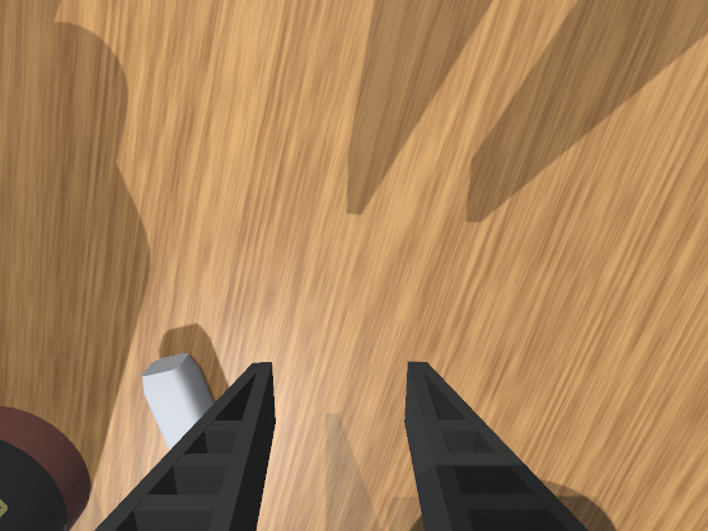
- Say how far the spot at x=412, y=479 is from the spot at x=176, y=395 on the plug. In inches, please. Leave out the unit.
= 4
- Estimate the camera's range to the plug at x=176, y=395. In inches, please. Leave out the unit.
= 6
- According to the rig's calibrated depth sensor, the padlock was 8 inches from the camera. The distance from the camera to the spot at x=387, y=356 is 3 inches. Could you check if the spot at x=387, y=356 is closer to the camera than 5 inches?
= yes
